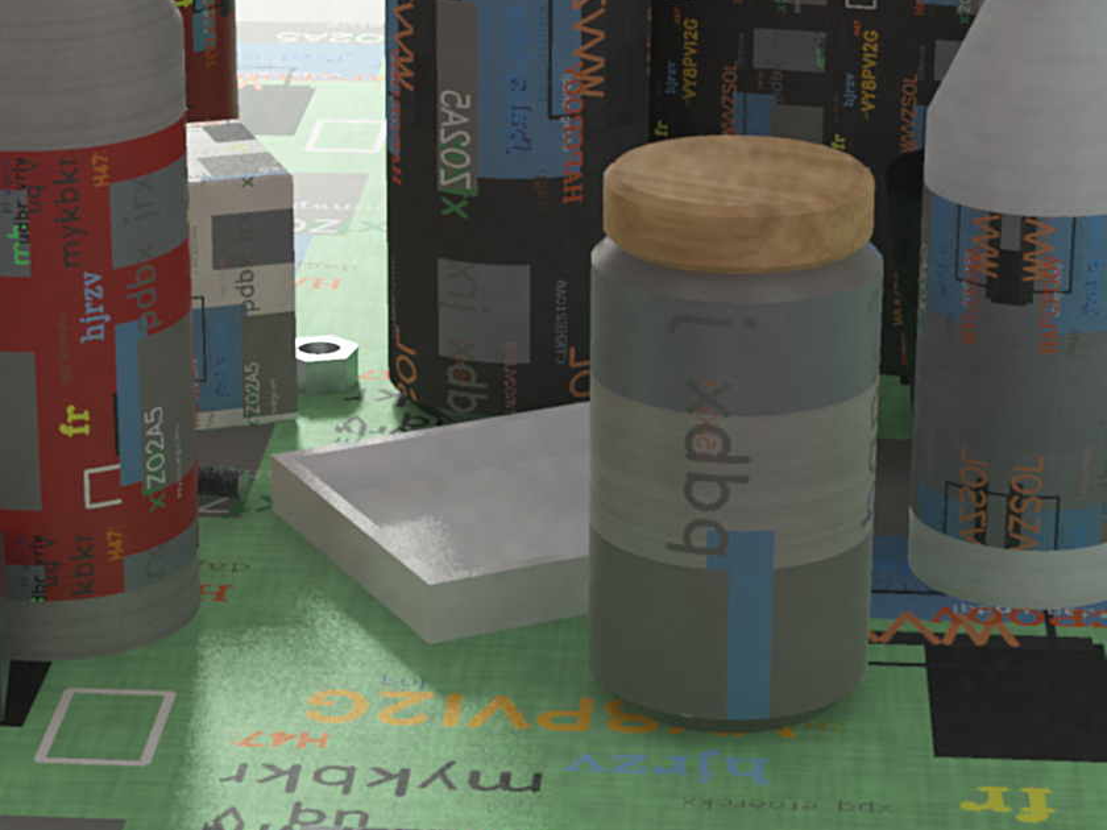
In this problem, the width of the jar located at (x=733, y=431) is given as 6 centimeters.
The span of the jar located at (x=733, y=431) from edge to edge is 6 centimeters.
